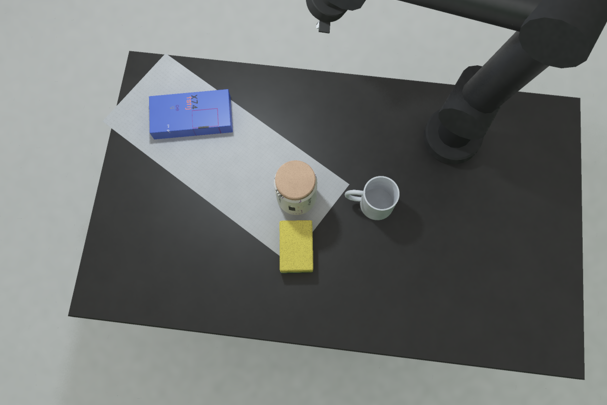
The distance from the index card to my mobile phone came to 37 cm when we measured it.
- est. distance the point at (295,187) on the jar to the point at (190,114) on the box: 31.9 cm
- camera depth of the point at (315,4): 101.4 cm
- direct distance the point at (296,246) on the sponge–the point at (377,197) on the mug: 21.3 cm
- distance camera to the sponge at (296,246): 116.8 cm
